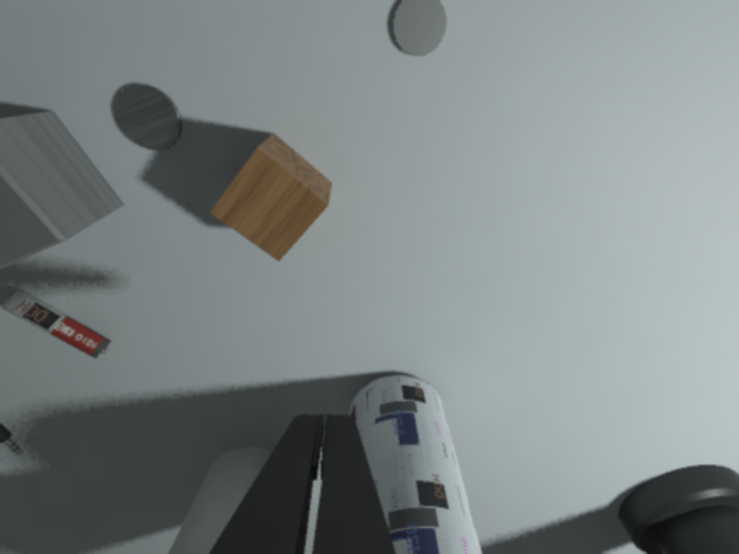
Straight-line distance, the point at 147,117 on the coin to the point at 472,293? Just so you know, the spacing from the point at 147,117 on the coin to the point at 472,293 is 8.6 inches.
8.6 inches
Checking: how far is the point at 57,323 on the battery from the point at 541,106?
12.7 inches
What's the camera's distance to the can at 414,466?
8.7 inches
